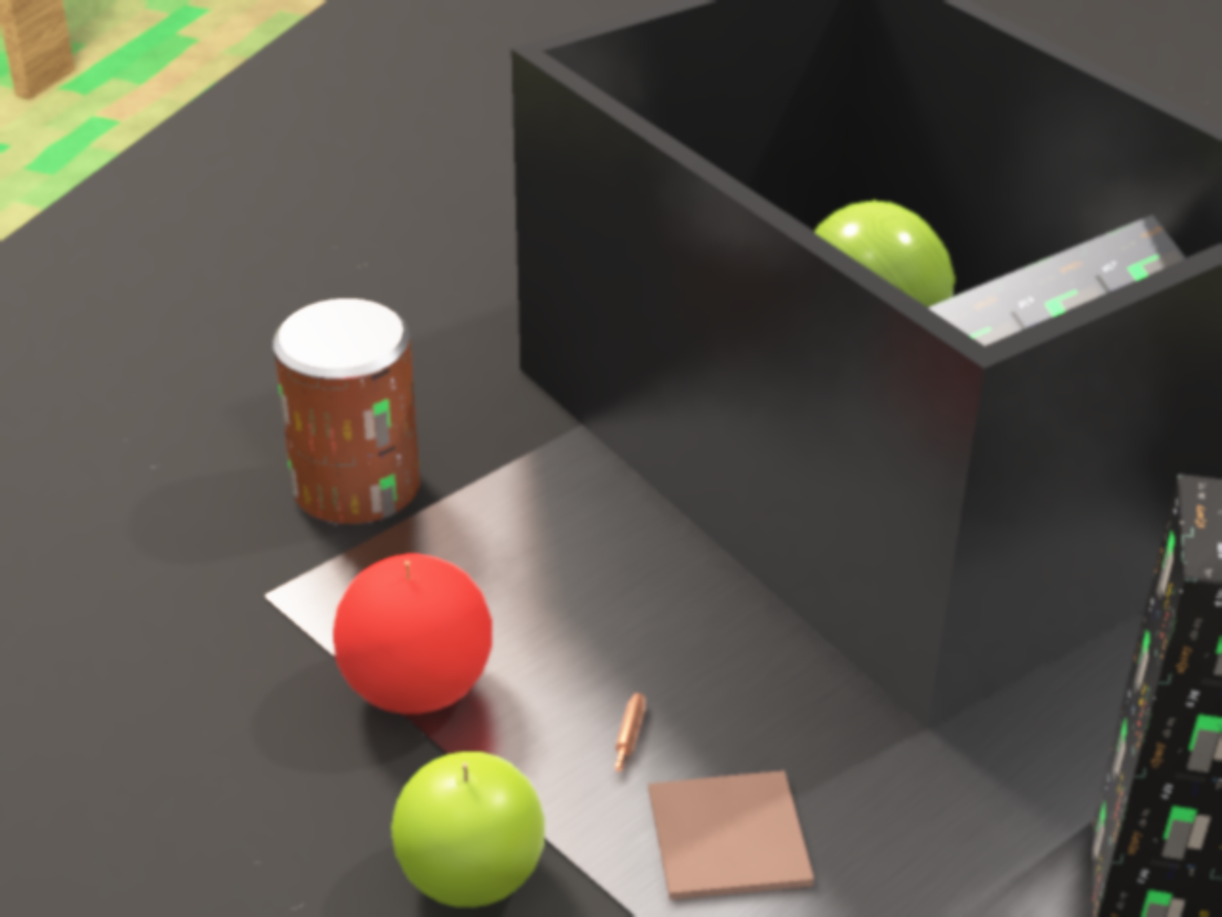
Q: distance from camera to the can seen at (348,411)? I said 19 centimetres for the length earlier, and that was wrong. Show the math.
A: Actual span ≈ 12.7 cm
Opposite edges: (338, 300), (355, 525)
Apparent span = √((355 - 338)² + (525 - 300)²) = 226 px
Focal length ≈ 1850 px
Distance = focal length · actual span / apparent span = 1850 · 12.7 / 226 = 104.0 cm
